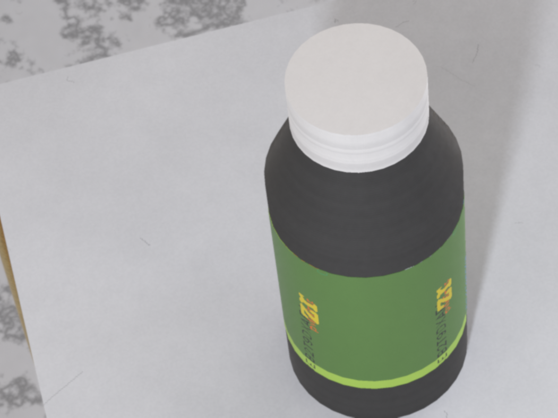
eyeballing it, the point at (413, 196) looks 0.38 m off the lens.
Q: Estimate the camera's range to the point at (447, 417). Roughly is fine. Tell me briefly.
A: Estimated at 0.56 m.
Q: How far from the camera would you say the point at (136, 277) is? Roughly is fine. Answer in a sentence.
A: It's about 0.59 m away.
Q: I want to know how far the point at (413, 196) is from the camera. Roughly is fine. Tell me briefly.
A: Roughly 0.5 m from the viewpoint.
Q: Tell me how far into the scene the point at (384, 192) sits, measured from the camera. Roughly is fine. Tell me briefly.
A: 0.49 m from the camera.
